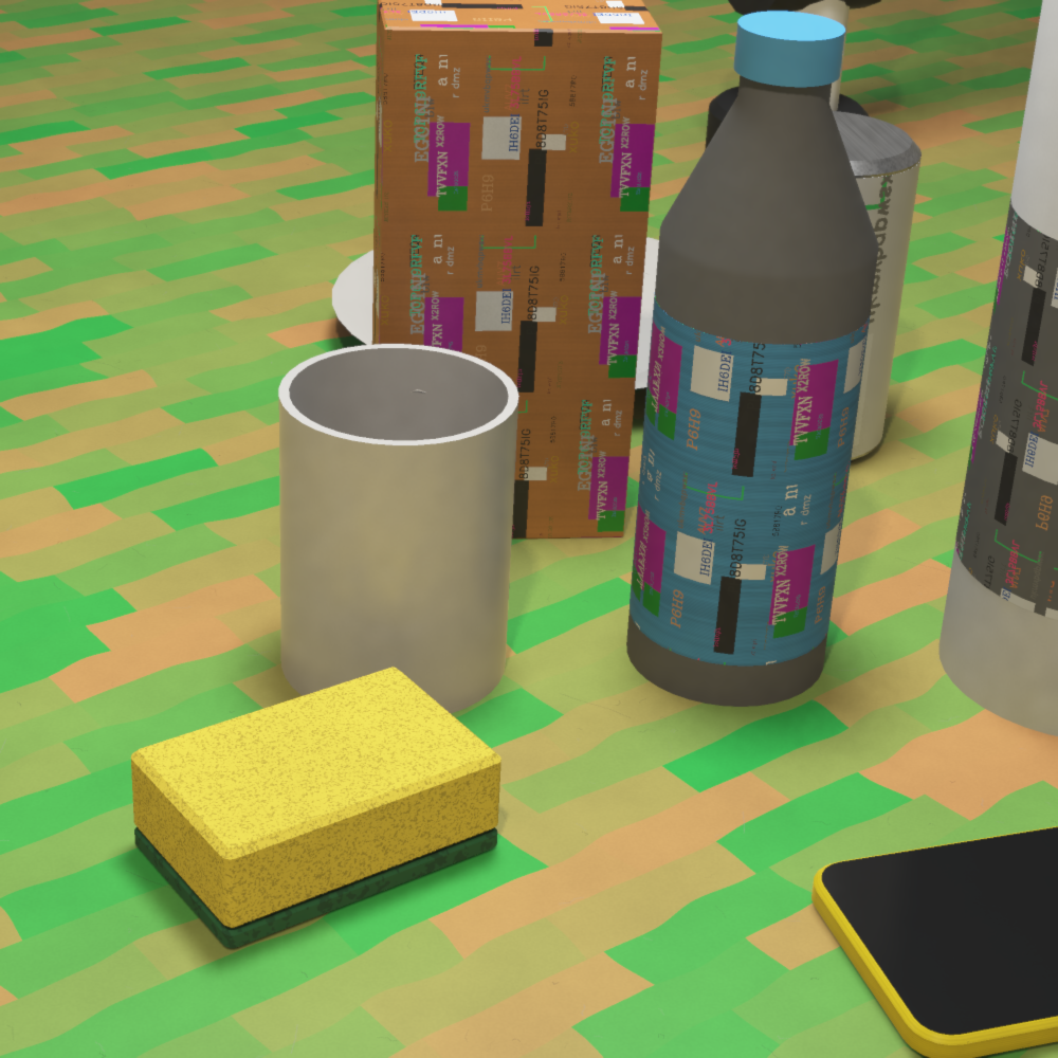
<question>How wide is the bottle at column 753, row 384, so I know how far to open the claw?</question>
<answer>Roughly 6.2 cm</answer>
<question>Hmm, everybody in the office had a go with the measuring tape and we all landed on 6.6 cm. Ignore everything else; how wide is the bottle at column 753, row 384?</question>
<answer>6.6 cm</answer>
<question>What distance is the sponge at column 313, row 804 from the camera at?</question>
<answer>Roughly 59.8 cm</answer>
